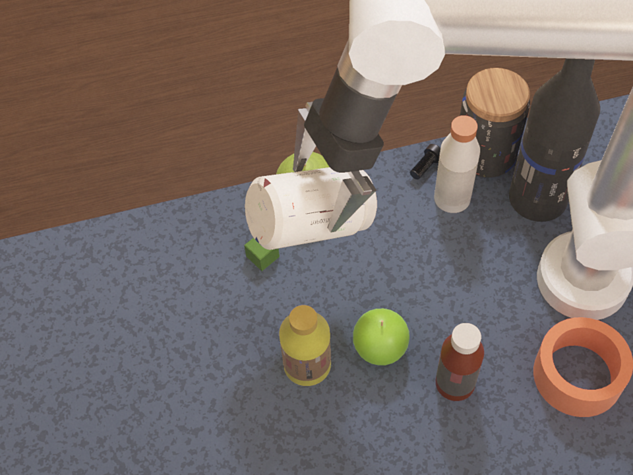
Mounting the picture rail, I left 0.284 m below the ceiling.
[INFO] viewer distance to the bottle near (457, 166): 1.149 m
